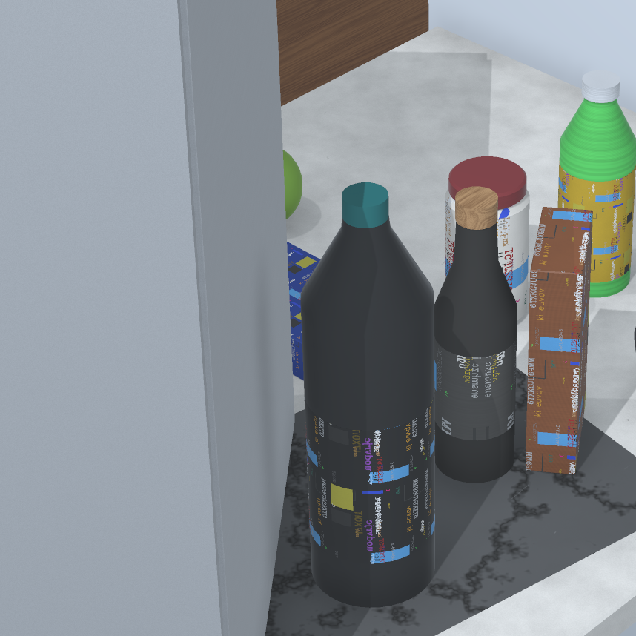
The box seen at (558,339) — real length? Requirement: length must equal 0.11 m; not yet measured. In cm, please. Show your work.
Depth ≈ 179.3 cm
Edge pixels: (552, 472), (563, 208)
Apparent size = sqrt((563 - 552)^2 + (472 - 208)^2) = 264 px
Focal length ≈ 2430 px
Physical size = depth * apparent size / focal length = 179.3 * 264 / 2430 = 19.5 cm
